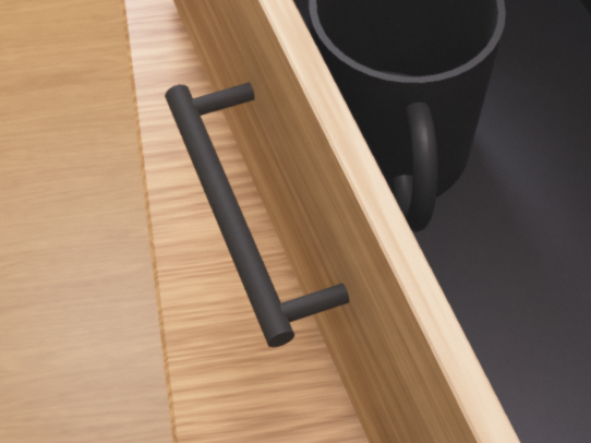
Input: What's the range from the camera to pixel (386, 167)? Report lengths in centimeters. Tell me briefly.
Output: The camera sees pixel (386, 167) at a depth of 52.5 cm.
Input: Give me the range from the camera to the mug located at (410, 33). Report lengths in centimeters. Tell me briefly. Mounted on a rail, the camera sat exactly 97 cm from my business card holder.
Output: The z-distance from the camera to the mug located at (410, 33) is 56.5 cm.
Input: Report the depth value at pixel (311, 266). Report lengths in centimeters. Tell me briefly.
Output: In camera coordinates, pixel (311, 266) has a depth of 49.8 cm.
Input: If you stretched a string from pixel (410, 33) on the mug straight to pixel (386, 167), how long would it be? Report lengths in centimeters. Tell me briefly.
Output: As the crow flies, pixel (410, 33) on the mug to pixel (386, 167) is 7.8 cm.
